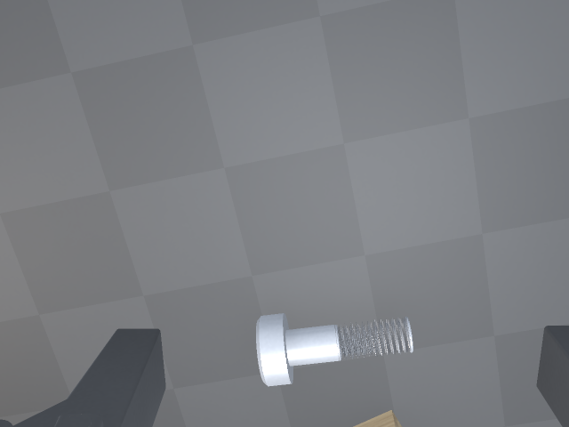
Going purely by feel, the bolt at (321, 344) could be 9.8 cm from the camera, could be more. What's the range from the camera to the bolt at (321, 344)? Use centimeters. 12.7
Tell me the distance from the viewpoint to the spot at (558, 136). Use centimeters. 12.2
